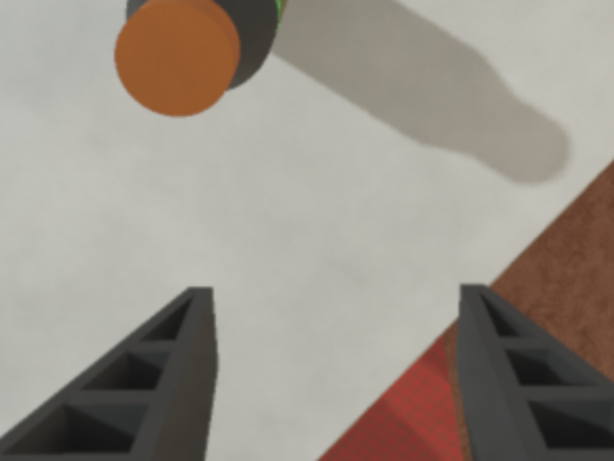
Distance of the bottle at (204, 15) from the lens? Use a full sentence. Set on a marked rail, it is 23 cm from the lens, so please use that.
The bottle at (204, 15) is at a depth of 23 cm.

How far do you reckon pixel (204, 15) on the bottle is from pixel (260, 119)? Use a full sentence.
The segment joining pixel (204, 15) on the bottle and pixel (260, 119) has a length of 17.1 cm.

